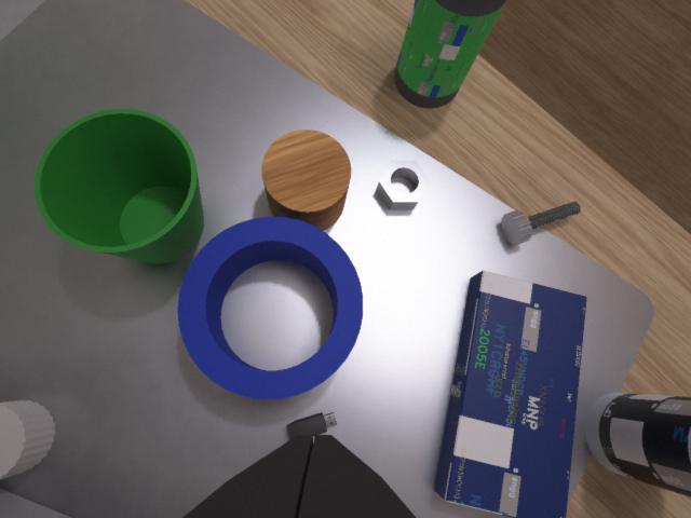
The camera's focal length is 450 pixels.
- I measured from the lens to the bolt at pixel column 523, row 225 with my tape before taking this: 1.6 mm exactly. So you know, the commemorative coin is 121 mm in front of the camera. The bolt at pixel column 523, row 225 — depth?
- About 311 mm, going by the photo. Is 1.6 mm a typo?
